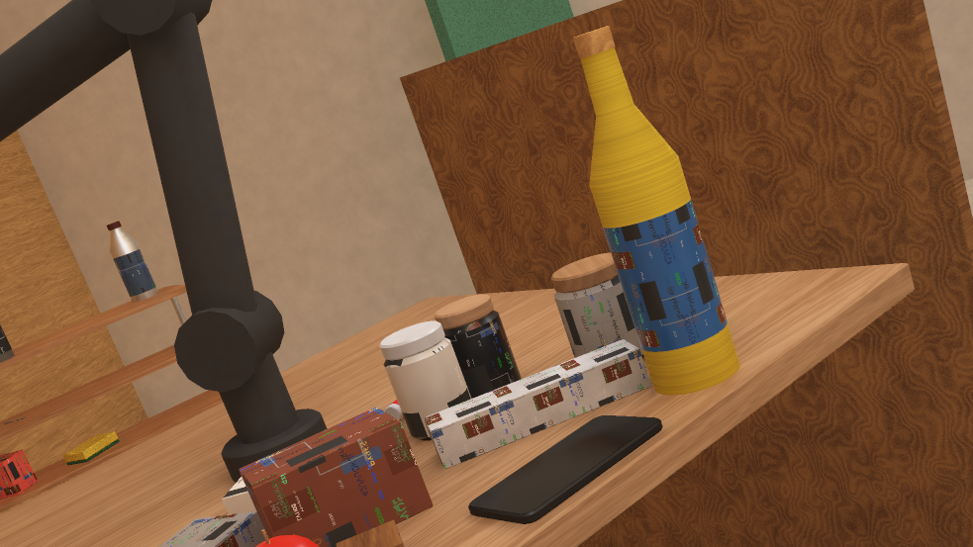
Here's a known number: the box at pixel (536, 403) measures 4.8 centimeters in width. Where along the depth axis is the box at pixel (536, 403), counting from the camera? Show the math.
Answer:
Physical size ≈ 4.8 cm, as given
Edge pixels: (528, 377), (548, 427)
Size in the image = √((548 - 528)² + (427 - 377)²) = 54 px
Focal length ≈ 1120 px
Depth = focal length × physical size / size in the image = 1120 × 4.8 / 54 = 99.6 cm
